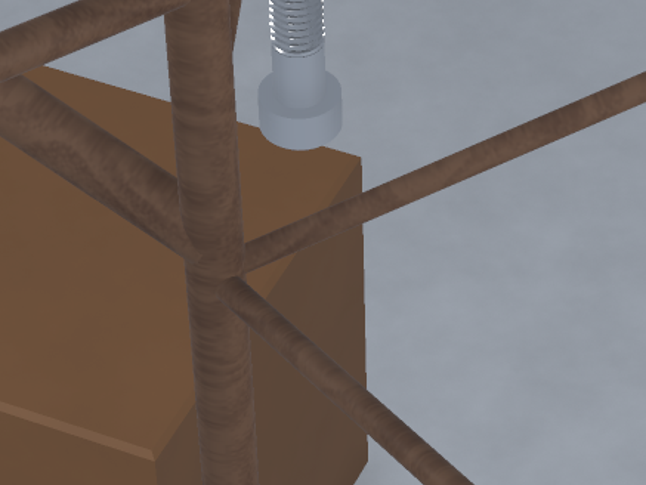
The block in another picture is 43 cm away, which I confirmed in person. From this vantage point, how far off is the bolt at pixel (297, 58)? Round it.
Roughly 62 cm
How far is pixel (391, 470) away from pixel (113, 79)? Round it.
Roughly 50 cm
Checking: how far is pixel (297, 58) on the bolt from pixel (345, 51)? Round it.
Roughly 179 cm
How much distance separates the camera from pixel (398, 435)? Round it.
Roughly 49 cm
